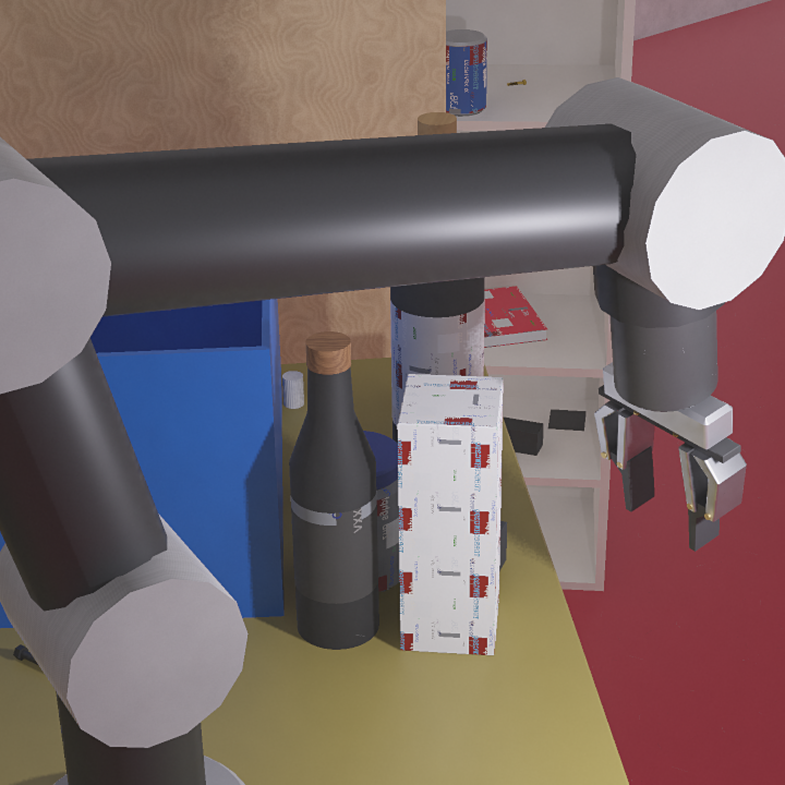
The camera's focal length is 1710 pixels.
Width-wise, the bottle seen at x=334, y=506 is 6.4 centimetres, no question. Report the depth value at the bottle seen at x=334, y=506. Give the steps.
Real span = 6.4 cm (from the question)
Endpoints: (290, 492), (375, 489)
Span in pixels = sqrt((375 - 290)^2 + (492 - 489)^2) = 85 px
Depth = focal length * real span / span in pixels = 1710 * 6.4 / 85 = 128.8 cm
